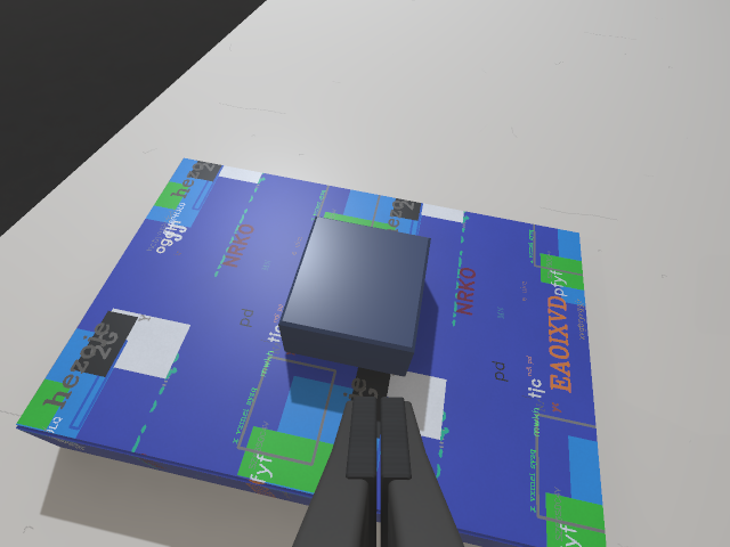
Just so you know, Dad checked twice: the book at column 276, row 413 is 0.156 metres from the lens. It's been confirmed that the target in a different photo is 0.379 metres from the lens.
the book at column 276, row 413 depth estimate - 0.156 metres.
